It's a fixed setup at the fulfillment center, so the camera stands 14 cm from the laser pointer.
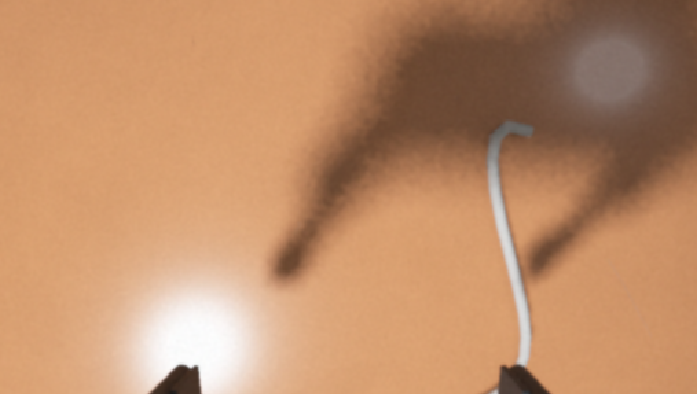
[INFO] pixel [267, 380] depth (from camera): 20.7 cm
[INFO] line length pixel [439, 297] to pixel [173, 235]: 12.4 cm
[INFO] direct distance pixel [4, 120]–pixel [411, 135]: 21 cm
